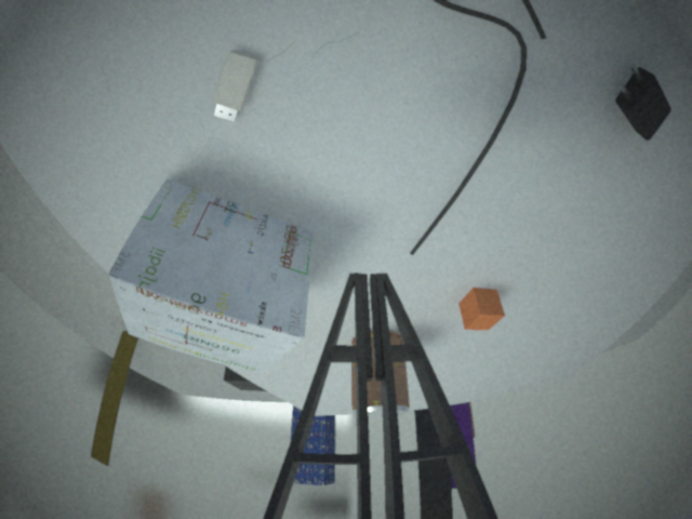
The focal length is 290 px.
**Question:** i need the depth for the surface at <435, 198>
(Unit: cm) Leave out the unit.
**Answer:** 21.3

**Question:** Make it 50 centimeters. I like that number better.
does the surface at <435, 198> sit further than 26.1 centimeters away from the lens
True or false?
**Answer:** False

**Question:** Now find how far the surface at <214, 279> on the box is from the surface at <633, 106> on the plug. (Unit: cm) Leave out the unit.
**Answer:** 31.3

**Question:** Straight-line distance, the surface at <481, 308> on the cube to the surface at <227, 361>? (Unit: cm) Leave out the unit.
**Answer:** 25.8

